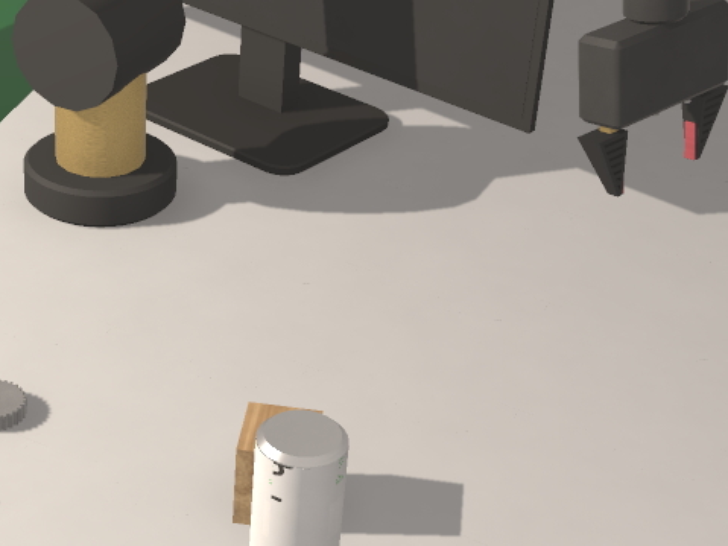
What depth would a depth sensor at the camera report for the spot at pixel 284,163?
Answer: 149.5 centimetres
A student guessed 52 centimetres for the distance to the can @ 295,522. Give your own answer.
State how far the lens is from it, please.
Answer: 93.7 centimetres
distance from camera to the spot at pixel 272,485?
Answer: 92.9 centimetres
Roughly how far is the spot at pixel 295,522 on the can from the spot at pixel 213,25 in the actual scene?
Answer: 95.3 centimetres
